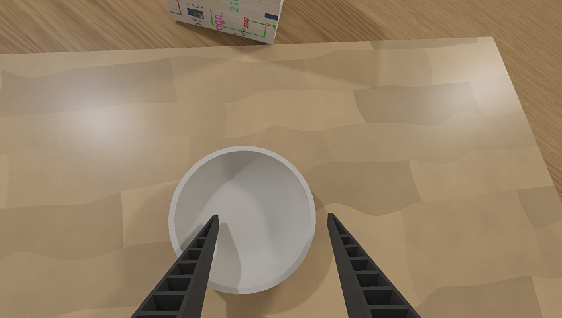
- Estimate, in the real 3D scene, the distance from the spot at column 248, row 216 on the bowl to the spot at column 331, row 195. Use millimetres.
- 55 mm
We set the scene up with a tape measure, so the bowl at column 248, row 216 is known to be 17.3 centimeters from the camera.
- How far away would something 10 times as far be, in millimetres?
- 1730 mm
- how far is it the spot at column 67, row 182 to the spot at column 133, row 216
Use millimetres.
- 43 mm
